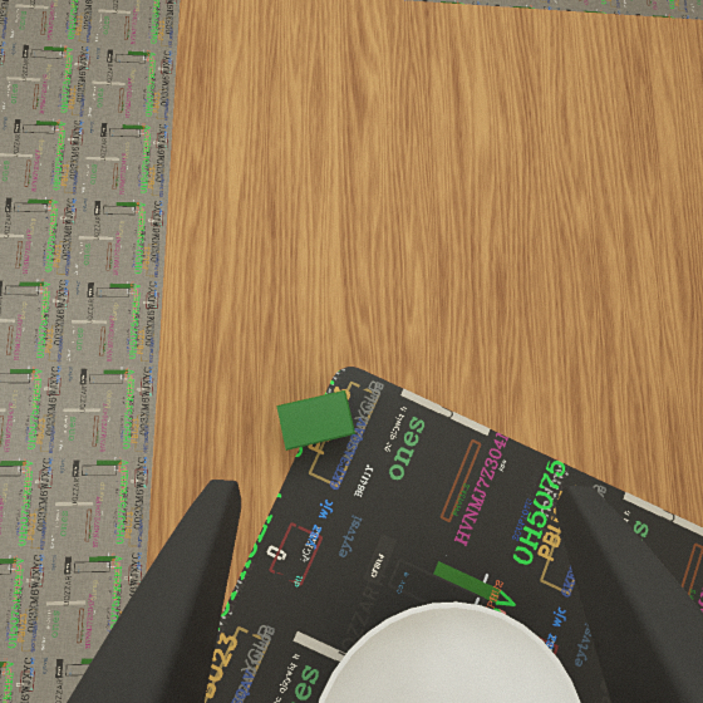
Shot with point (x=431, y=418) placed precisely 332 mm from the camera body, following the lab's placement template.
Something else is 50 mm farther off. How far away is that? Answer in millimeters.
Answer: 382 mm.
